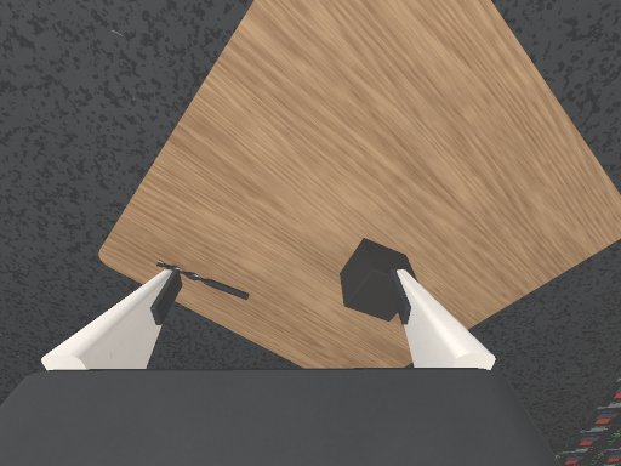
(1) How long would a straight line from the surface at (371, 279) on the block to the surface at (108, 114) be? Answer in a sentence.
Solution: I get 22.1cm.
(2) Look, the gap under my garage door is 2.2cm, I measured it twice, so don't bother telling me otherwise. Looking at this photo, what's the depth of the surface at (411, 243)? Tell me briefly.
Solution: Around 27.1cm.
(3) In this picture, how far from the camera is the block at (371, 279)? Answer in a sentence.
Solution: It's about 23.6cm away.
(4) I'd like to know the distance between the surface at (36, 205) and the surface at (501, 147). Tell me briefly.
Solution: Close to 36.5cm.
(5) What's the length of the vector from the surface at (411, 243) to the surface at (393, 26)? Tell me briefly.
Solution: roughly 16.3cm
